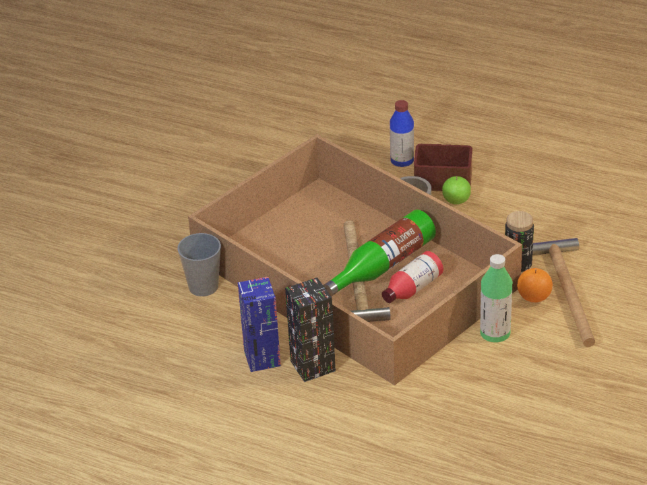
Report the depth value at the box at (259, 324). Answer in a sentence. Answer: The range from the camera to the box at (259, 324) is 11.2 ft.
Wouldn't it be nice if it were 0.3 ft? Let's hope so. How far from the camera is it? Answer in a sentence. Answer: The distance from the camera to the box at (259, 324) is 11.2 ft.
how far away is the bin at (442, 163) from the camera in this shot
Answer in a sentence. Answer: The camera depth at the bin at (442, 163) is 13.1 ft.
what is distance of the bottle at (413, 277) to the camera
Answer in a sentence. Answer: The range from the camera to the bottle at (413, 277) is 11.8 ft.
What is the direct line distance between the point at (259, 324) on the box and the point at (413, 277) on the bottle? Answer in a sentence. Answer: The straight-line distance between the point at (259, 324) on the box and the point at (413, 277) on the bottle is 1.3 ft.
